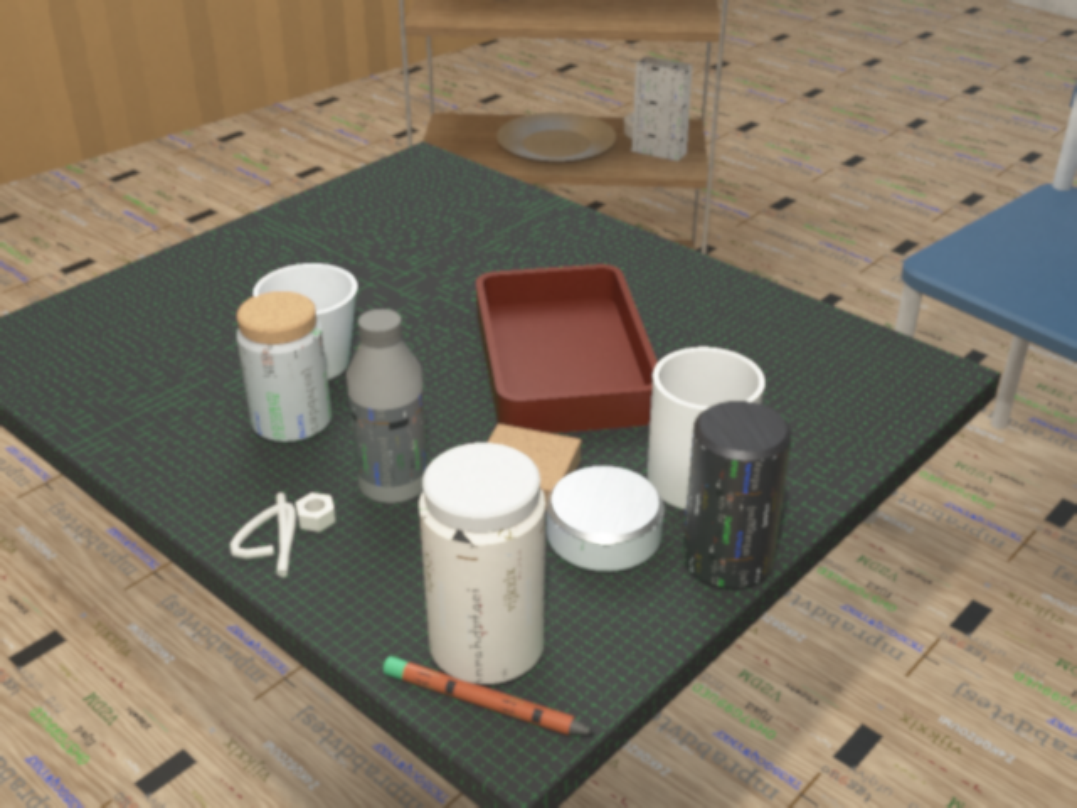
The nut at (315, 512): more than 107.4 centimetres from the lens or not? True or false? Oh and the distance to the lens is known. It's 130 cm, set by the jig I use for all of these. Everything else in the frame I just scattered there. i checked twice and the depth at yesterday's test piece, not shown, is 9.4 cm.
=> true
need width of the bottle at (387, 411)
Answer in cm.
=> 7.4 centimetres
